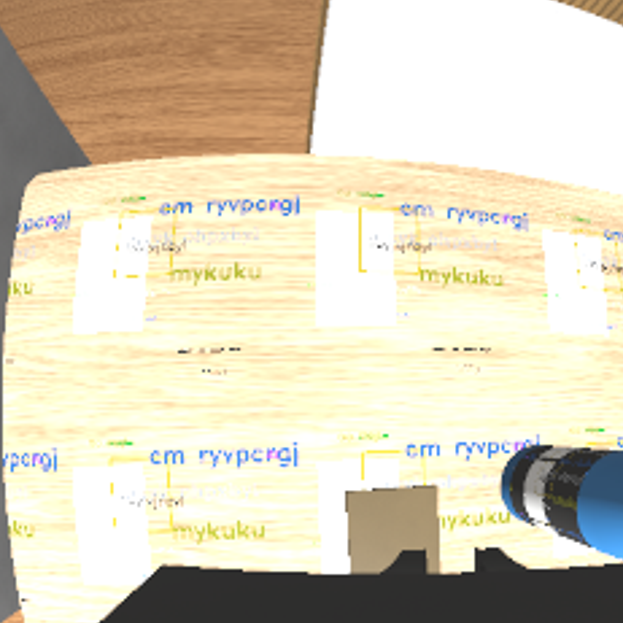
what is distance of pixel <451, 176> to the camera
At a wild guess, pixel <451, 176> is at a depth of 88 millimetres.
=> About 326 millimetres.
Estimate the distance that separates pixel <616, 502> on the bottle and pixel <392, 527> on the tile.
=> About 137 millimetres.
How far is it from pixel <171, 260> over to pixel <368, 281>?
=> About 123 millimetres.
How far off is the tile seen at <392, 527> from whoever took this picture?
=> About 267 millimetres.
